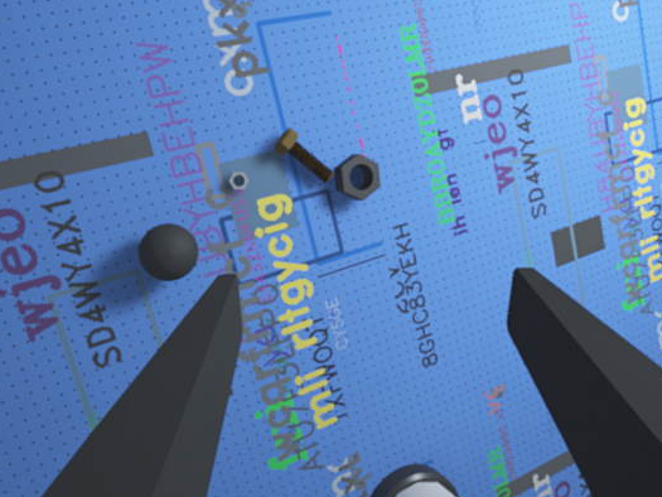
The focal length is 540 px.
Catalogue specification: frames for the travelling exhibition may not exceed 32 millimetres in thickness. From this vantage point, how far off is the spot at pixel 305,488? 446 millimetres
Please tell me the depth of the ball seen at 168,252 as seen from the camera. 351 millimetres
